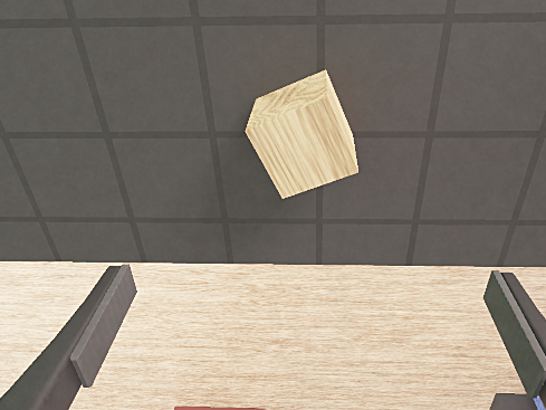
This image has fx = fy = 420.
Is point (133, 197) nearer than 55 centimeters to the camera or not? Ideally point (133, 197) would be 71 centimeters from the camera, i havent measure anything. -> yes
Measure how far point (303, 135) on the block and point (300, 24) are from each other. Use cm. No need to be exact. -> I'd say 4 centimeters.
